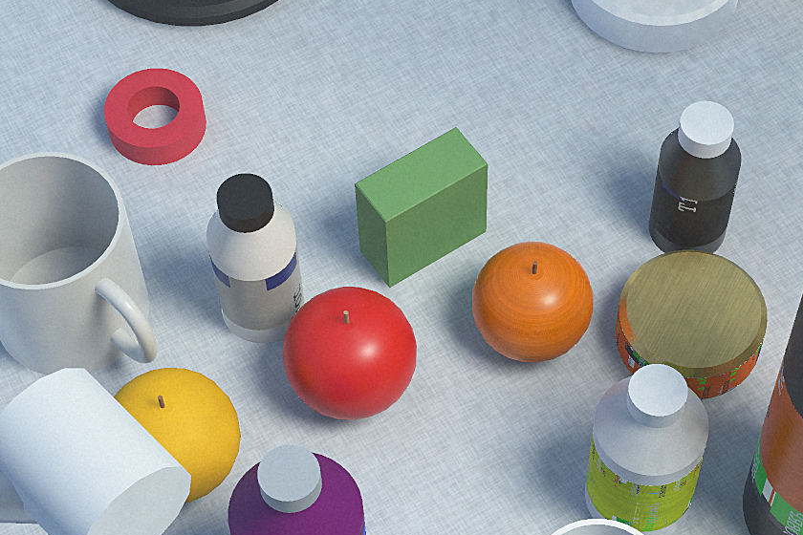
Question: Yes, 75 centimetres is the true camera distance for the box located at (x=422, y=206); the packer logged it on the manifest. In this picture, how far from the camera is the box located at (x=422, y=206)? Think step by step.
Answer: Distance from the camera ~ 75.0 cm (from the question)
So the depth is 75.0 cm.
